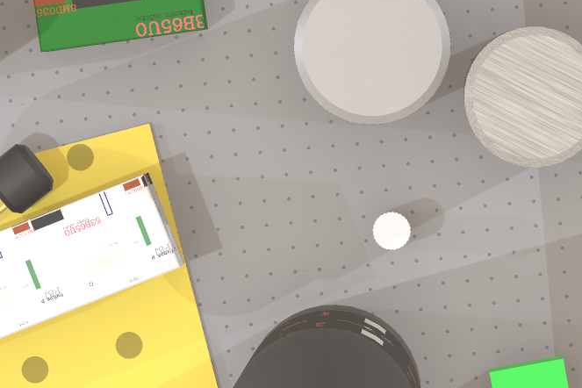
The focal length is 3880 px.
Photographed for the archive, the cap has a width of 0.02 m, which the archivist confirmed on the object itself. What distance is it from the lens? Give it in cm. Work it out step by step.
True span = 2.0 cm (from the question)
Opposite edges: (373, 229), (410, 229)
Span in the image = 410 − 373 = 37 px
Depth = focal length × true span / span in the image = 3880 × 2.0 / 37 = 209.7 cm
